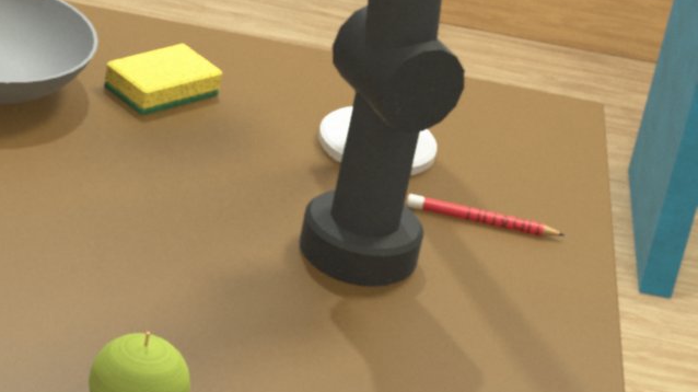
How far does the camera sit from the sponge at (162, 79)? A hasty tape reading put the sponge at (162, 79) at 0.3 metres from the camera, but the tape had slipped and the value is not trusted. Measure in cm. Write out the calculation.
True span ≈ 9.2 cm
Edge pixels: (112, 92), (213, 67)
Span in the image = √((213 - 112)² + (92 - 67)²) = 104 px
Focal length ≈ 2410 px
Depth = focal length × true span / span in the image = 2410 × 9.2 / 104 = 213.2 cm
